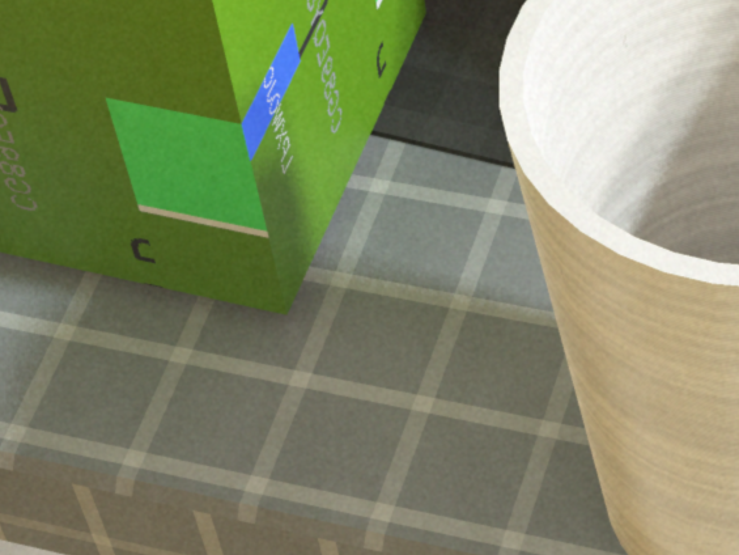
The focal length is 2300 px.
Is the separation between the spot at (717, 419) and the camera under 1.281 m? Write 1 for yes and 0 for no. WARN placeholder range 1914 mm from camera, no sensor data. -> 1
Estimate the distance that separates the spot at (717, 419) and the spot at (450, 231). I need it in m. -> 0.108 m
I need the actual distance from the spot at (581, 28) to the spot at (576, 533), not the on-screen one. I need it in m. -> 0.087 m
